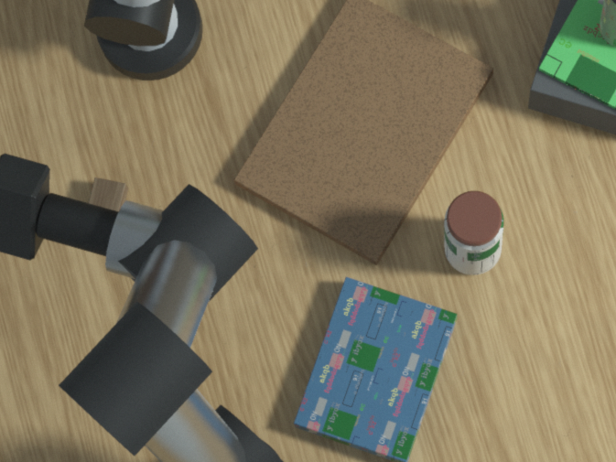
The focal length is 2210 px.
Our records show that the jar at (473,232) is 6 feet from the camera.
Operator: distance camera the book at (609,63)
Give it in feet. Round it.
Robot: 6
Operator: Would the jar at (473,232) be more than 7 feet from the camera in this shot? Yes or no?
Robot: No.
